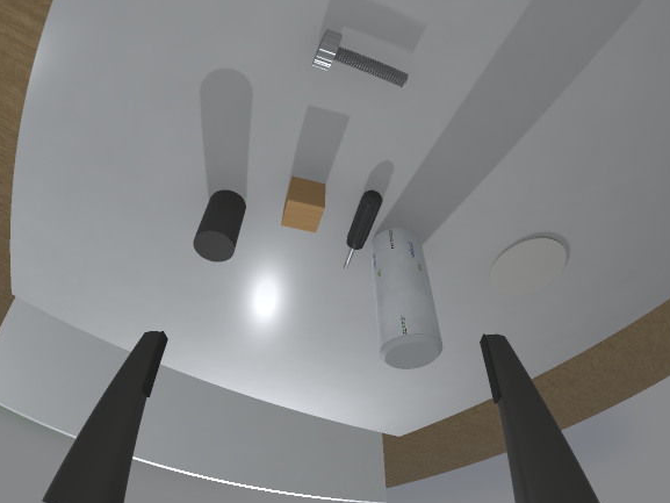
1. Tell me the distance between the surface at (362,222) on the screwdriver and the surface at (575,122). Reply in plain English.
In the real scene, the surface at (362,222) on the screwdriver and the surface at (575,122) are separated by 221 mm, point to point.
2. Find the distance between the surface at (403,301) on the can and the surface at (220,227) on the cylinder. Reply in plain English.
The surface at (403,301) on the can and the surface at (220,227) on the cylinder are 165 mm apart.
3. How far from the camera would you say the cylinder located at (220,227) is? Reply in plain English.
Relative to the camera, the cylinder located at (220,227) sits at a depth of 312 mm.
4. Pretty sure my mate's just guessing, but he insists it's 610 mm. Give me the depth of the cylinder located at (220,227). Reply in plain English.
The distance from the camera to the cylinder located at (220,227) is 312 mm.
